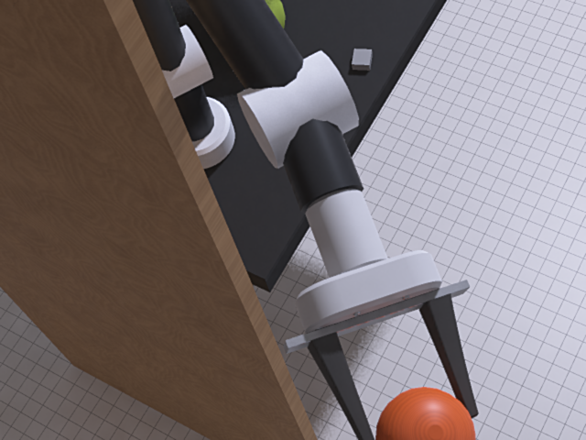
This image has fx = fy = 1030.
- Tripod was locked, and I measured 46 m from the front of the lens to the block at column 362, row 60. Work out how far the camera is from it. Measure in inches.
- 46 m can't be right. It looks like about 45.6 inches.
